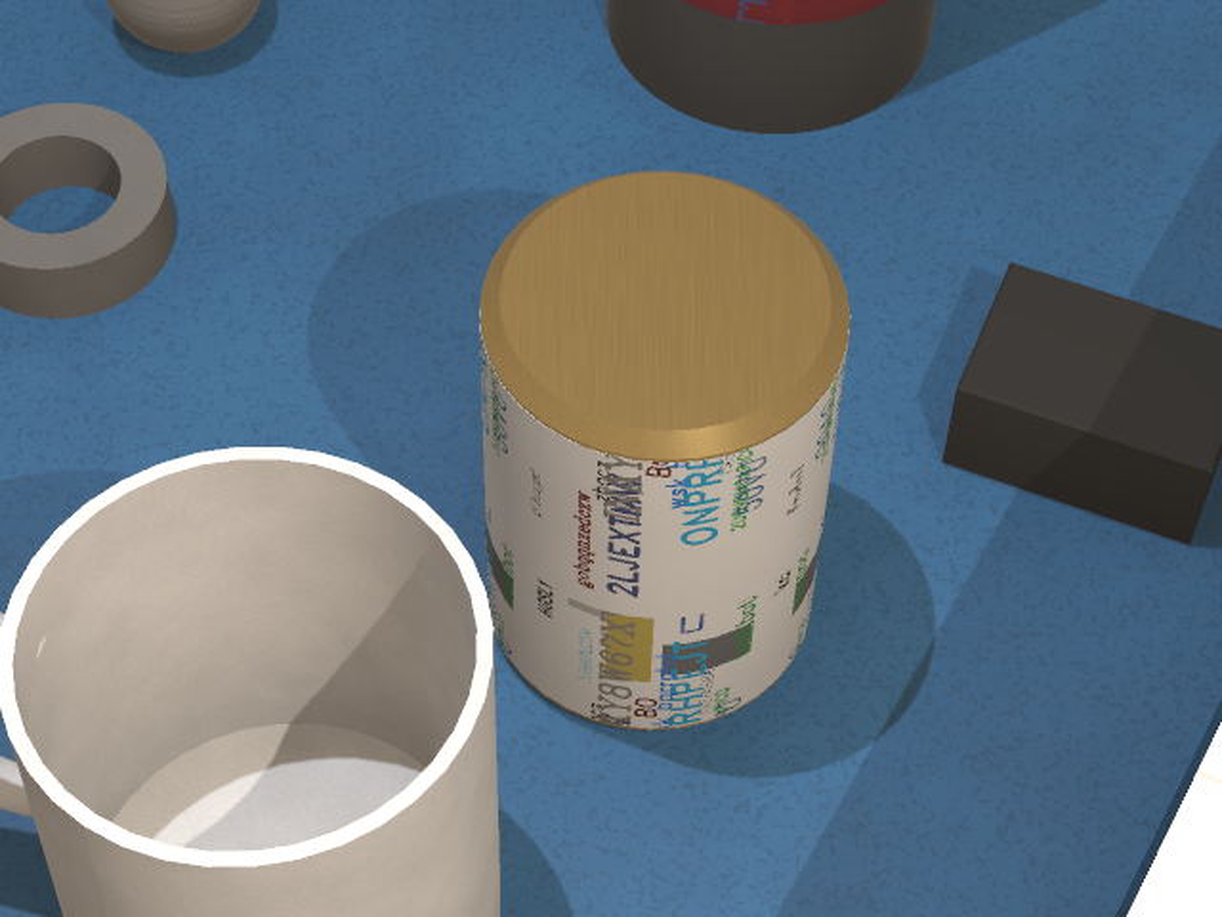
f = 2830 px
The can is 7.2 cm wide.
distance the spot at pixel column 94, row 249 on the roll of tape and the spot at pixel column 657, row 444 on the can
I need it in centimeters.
20.2 cm
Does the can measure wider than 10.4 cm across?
No
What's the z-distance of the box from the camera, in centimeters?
65.2 cm
